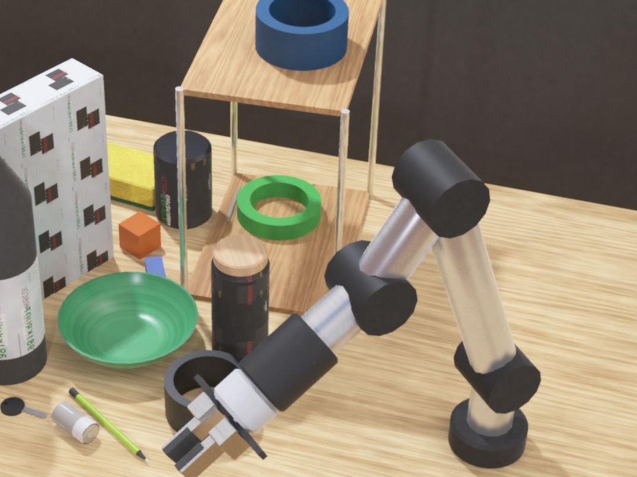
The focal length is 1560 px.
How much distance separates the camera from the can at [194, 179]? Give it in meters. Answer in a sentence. The camera is 1.96 meters from the can at [194, 179].
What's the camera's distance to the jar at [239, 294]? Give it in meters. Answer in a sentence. Its depth is about 1.74 meters.
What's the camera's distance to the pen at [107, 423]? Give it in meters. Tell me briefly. Roughly 1.72 meters.
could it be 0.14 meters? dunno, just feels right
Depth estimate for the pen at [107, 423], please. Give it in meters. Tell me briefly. Around 1.72 meters.
